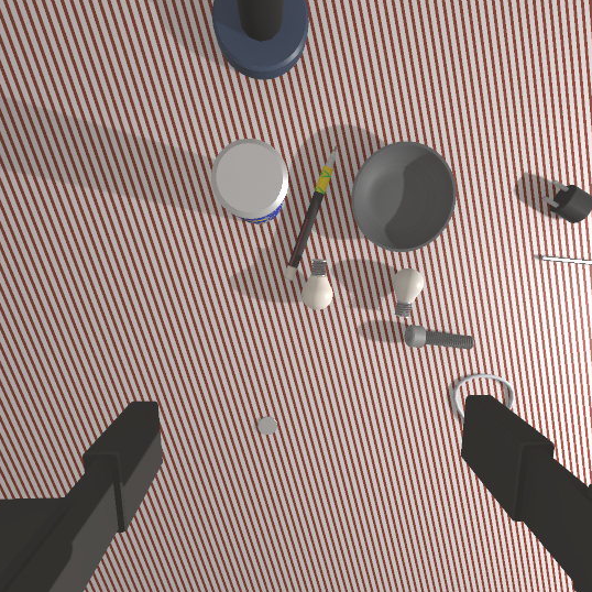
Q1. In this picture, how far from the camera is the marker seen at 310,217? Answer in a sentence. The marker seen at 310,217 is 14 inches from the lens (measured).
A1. It's 14 inches away.

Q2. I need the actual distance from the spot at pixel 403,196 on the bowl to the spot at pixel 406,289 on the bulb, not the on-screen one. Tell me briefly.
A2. Straight line: 3.9 inches.

